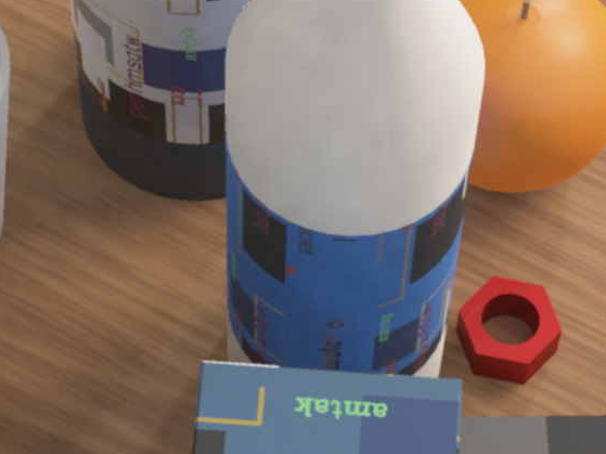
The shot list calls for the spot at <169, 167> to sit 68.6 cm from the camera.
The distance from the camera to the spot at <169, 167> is 89.7 cm.
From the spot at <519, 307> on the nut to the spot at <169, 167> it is 13.6 cm.
